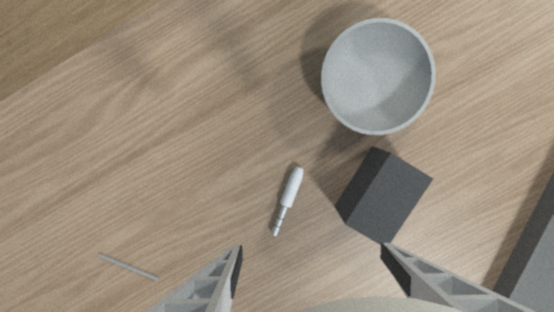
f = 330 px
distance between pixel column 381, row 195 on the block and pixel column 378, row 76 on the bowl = 4 in
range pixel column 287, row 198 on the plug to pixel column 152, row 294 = 6.2 in
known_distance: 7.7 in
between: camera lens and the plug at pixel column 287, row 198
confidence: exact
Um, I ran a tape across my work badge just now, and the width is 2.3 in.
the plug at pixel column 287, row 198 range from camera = 7.7 in
